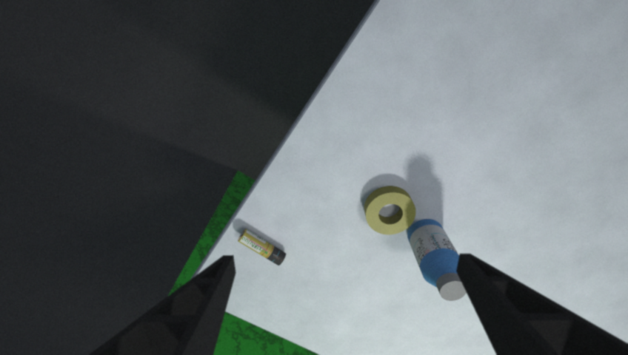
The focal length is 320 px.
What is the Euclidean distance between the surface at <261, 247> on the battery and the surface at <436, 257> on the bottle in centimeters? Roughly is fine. 23 cm
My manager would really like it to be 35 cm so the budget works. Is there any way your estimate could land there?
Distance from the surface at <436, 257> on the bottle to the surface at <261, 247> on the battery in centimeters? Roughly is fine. 23 cm
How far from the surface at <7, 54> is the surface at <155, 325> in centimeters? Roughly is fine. 156 cm
